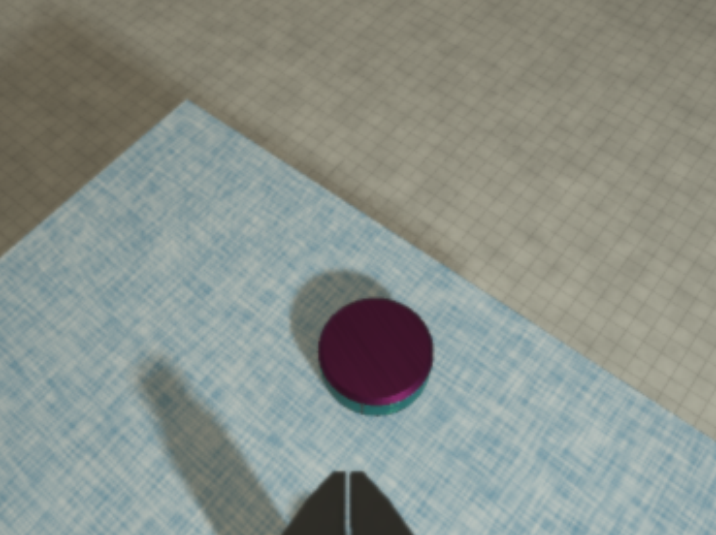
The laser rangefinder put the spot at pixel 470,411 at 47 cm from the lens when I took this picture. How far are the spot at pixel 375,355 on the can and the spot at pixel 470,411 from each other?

Approx. 8.4 cm.

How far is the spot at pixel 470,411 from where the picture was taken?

47 cm.

